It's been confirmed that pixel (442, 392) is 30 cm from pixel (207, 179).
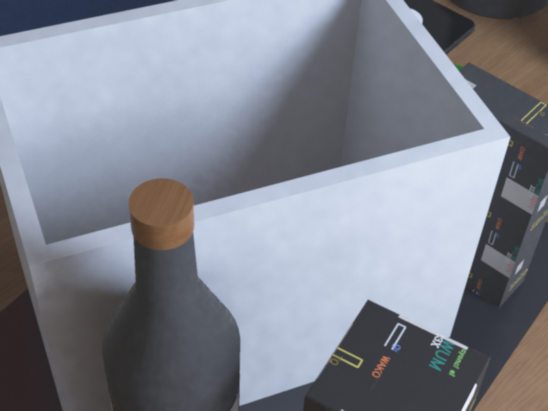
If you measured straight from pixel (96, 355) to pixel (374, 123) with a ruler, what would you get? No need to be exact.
24 cm
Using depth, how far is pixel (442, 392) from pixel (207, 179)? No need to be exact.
30 cm
